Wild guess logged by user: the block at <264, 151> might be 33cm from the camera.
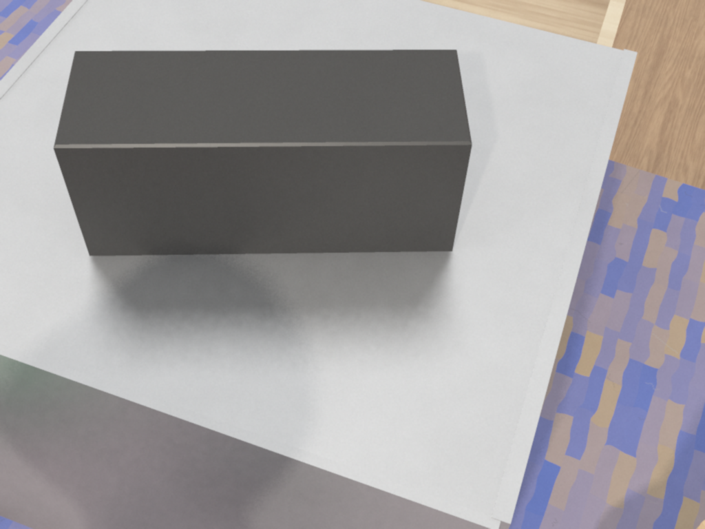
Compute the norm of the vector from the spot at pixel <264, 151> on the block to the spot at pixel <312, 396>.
Straight line: 8.6cm.
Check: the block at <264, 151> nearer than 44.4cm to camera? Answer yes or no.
yes
